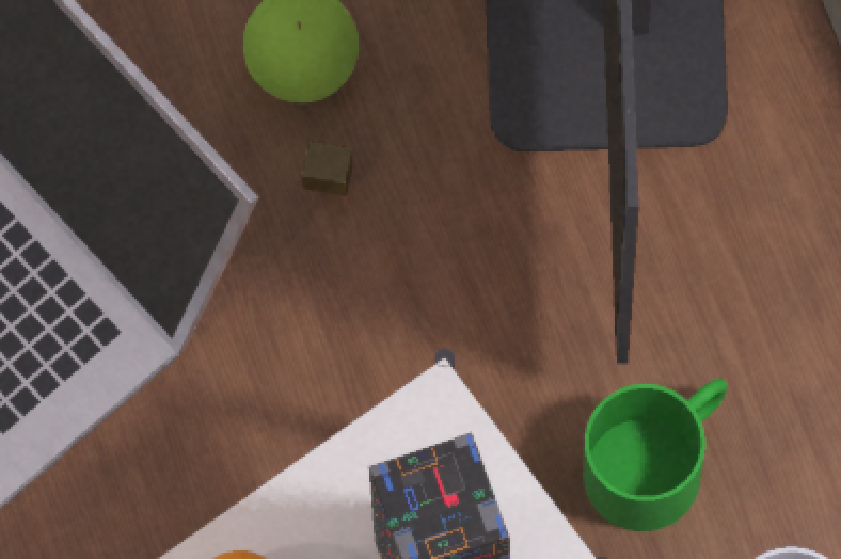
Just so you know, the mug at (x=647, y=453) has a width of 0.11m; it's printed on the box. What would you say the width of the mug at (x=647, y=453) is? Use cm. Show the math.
Physical size ≈ 11.0 cm (from the question)
No estimate is needed, so the answer is 11.0 cm.
